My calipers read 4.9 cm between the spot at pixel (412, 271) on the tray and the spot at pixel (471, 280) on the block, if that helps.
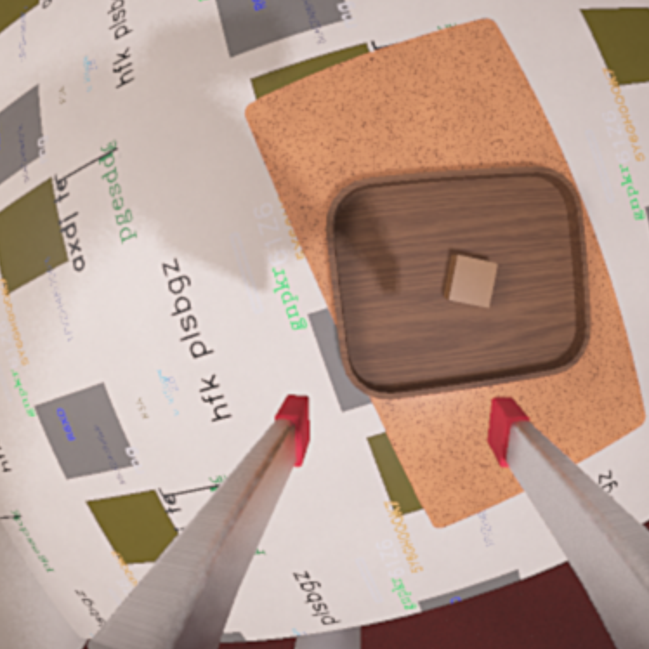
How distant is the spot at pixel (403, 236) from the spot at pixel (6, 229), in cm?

41.3

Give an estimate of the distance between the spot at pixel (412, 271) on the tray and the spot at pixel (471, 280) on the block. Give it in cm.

4.9

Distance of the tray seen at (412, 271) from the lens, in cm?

33.3

